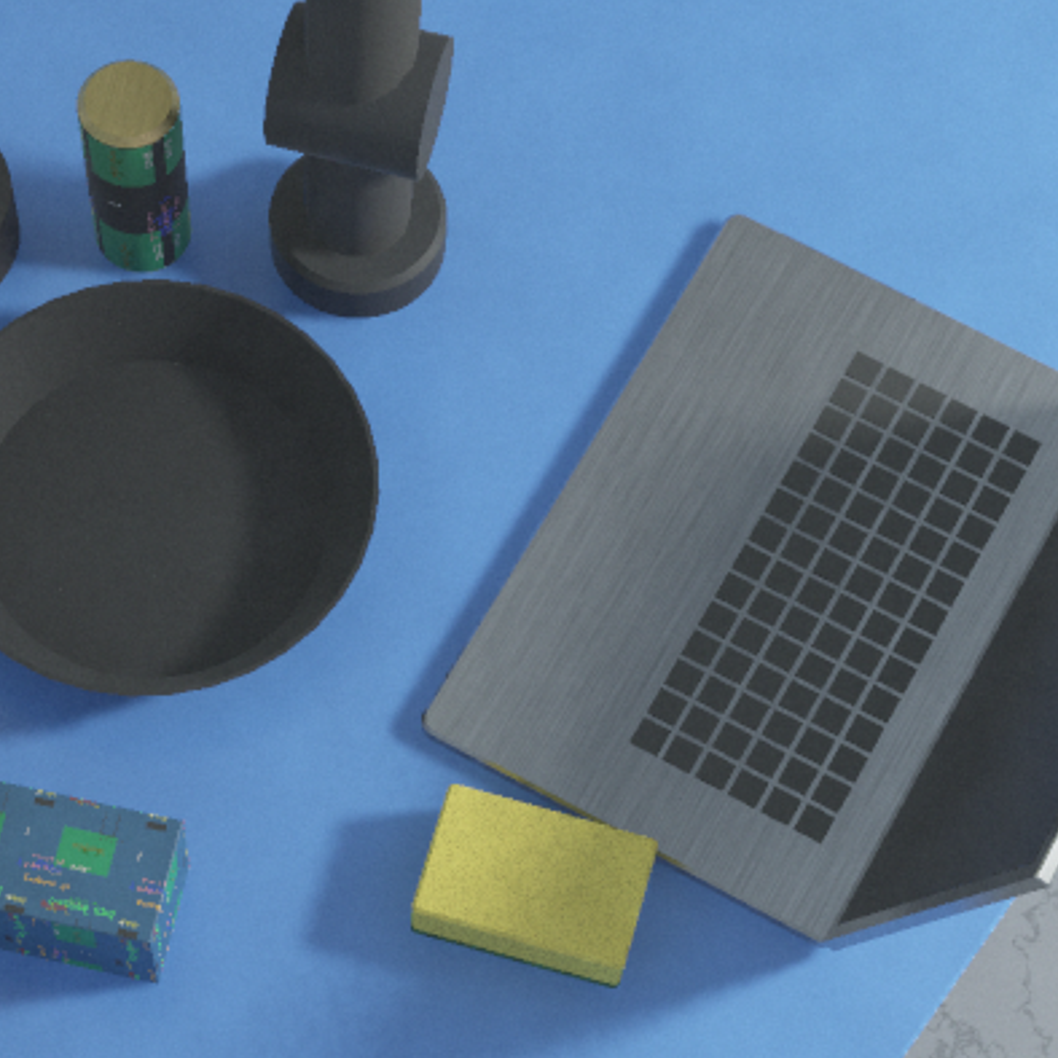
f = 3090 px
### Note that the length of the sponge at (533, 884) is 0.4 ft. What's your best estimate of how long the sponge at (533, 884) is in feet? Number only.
0.4

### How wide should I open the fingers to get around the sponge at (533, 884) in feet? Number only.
0.3

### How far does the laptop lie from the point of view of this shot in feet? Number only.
6

